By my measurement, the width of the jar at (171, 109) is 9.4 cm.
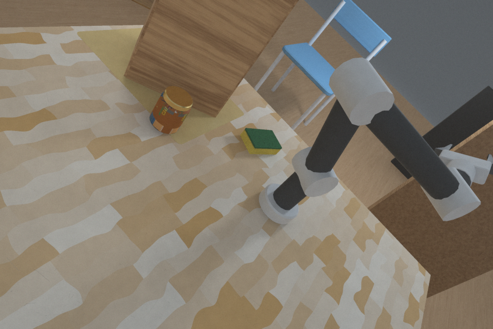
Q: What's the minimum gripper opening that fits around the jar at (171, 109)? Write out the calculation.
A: Physical size = 9.4 cm, as given
Answer: 9.4 cm
